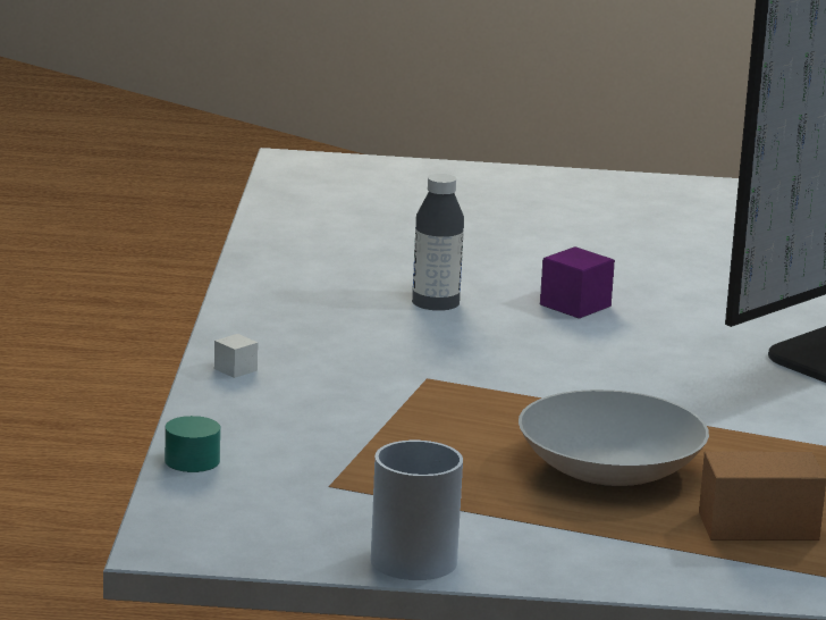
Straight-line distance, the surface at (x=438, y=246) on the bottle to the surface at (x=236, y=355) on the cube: 1 foot.
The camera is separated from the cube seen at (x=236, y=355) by 9.1 feet.
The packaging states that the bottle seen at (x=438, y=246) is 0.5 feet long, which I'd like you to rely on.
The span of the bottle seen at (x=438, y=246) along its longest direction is 0.5 feet.
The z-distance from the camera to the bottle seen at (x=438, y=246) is 10.2 feet.
